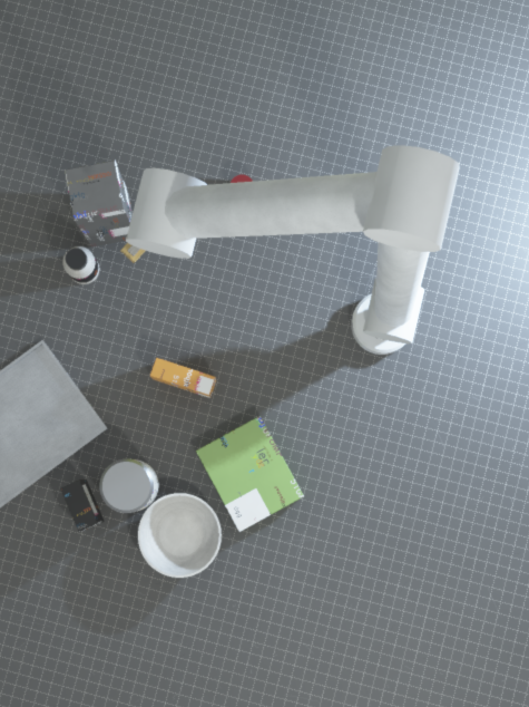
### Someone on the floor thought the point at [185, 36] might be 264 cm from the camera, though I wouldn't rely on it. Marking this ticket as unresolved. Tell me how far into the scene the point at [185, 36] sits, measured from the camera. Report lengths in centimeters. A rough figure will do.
193 cm

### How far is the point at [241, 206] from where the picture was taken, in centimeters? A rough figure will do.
119 cm

